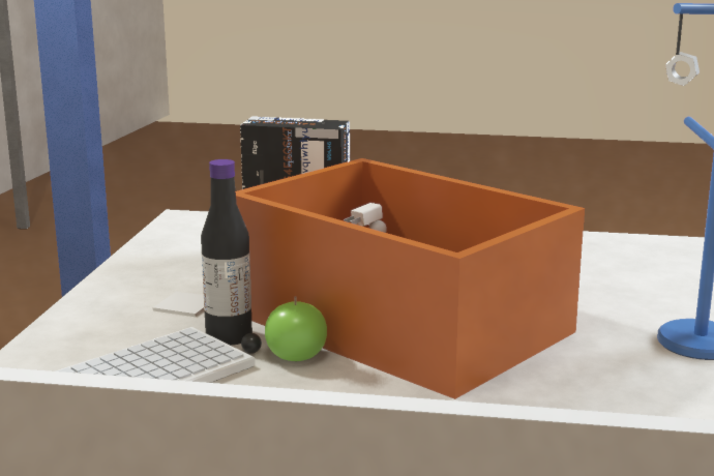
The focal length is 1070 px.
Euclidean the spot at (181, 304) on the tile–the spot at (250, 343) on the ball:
0.19 m
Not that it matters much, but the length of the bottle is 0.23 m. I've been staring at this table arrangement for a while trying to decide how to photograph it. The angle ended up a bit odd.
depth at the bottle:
1.29 m
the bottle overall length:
0.23 m
